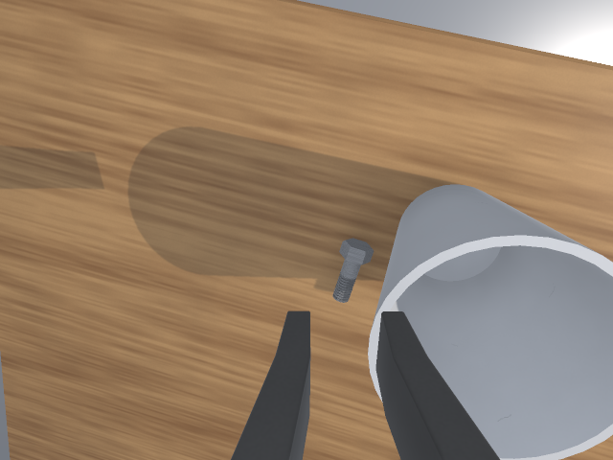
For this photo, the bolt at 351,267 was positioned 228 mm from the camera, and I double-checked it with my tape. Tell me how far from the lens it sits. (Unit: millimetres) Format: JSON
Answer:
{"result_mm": 228}
